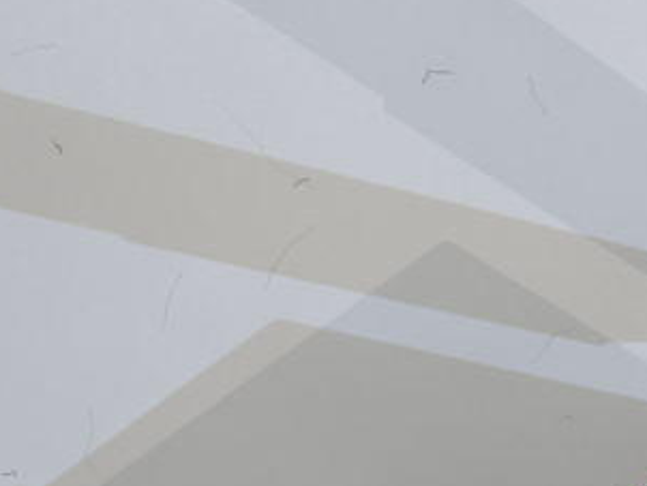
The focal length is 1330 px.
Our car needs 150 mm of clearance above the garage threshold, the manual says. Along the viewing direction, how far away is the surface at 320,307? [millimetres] ~142 mm
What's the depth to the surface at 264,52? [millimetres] ~124 mm
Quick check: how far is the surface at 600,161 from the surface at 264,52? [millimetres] ~35 mm
